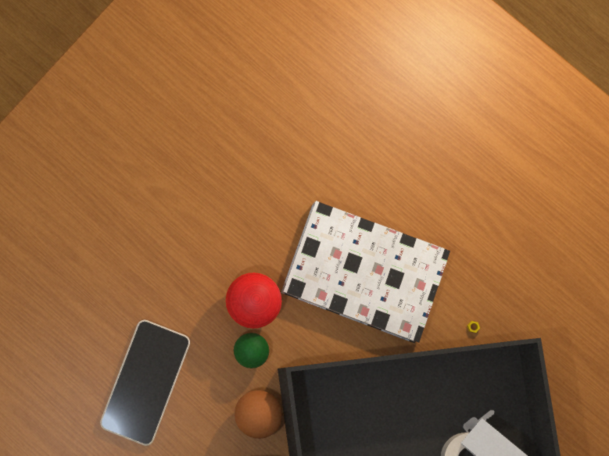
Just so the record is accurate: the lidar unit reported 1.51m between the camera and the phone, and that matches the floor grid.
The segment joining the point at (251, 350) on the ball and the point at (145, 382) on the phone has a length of 0.13m.
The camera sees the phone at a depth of 1.51m.
